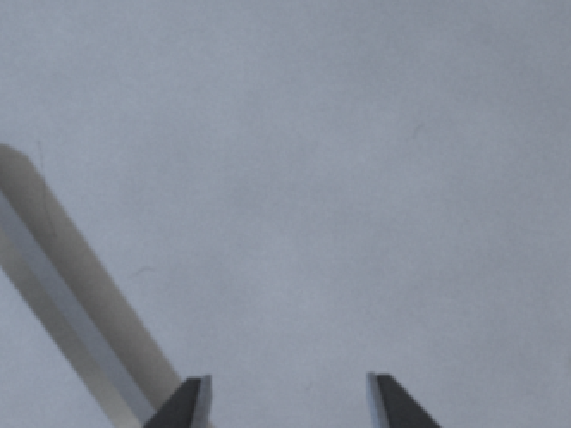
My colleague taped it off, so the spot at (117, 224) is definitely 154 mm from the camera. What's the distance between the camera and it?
154 mm.
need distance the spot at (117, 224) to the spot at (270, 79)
42 mm.
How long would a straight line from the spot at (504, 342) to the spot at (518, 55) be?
59 mm.
